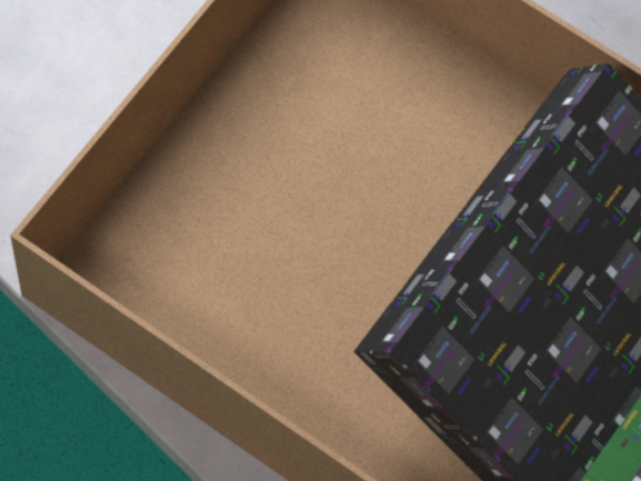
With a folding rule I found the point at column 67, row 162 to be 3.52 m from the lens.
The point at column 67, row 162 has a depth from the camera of 3.52 m.
